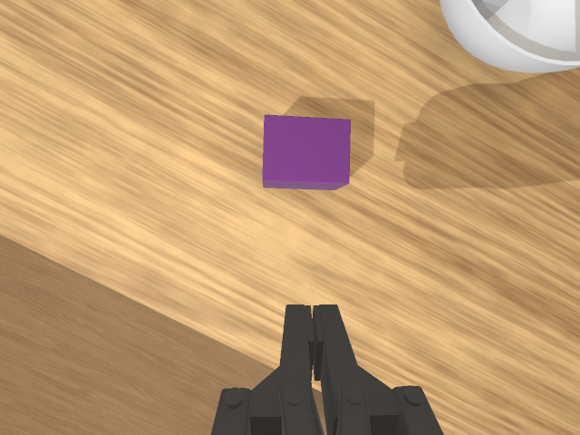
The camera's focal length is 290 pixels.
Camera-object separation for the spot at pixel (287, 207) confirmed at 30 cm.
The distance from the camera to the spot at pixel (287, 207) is 30 cm.
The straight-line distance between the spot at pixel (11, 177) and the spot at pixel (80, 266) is 10.8 cm.
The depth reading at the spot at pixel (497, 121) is 31.9 cm.
